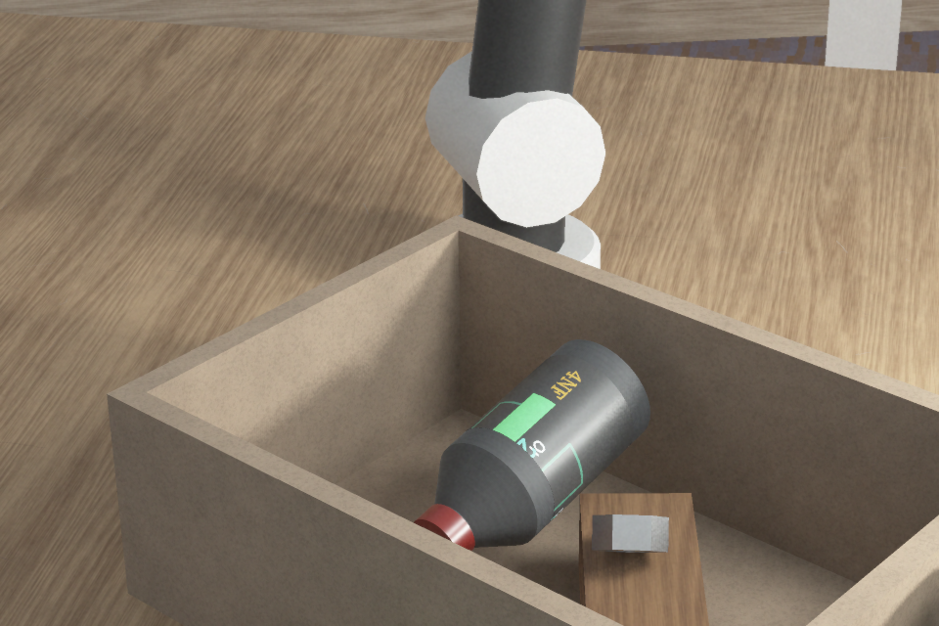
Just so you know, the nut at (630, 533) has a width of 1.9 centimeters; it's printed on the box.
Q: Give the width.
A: 1.9 centimeters
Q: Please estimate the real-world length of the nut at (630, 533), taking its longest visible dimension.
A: 4.1 centimeters
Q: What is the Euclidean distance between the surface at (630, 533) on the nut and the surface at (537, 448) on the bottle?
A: 7.7 centimeters
